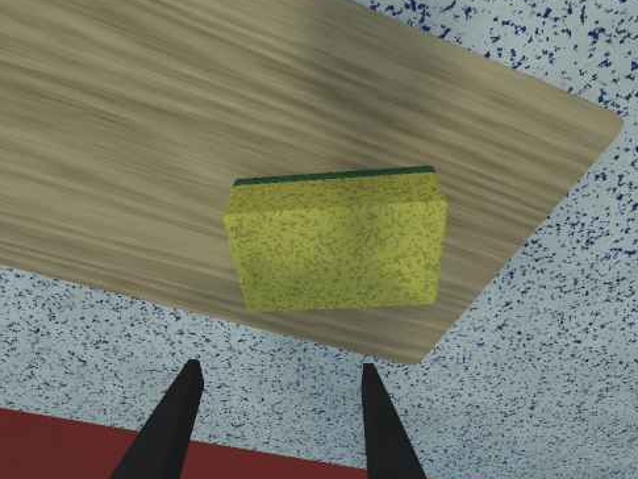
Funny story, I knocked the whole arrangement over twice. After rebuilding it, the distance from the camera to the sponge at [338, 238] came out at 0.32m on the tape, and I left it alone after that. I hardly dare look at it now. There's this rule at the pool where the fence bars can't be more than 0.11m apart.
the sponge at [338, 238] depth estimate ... 0.32m
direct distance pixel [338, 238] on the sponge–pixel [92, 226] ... 0.22m
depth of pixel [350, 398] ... 0.55m
